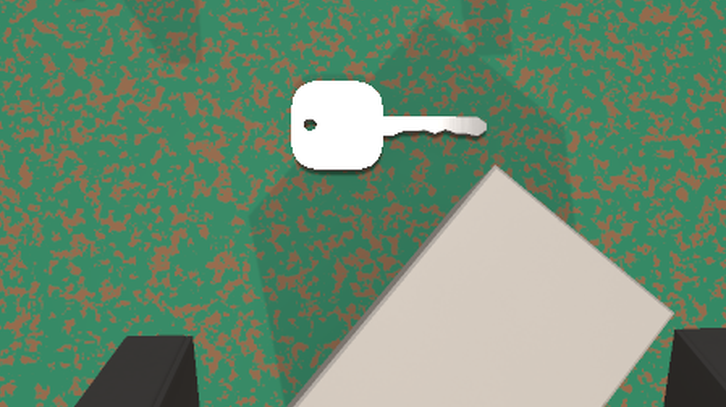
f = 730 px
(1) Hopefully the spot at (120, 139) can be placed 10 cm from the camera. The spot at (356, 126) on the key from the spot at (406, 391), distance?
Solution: 9.3 cm
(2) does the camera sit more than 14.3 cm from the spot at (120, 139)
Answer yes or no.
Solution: yes
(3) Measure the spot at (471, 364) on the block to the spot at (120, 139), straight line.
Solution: 12.9 cm
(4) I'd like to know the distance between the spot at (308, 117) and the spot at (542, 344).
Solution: 10.3 cm
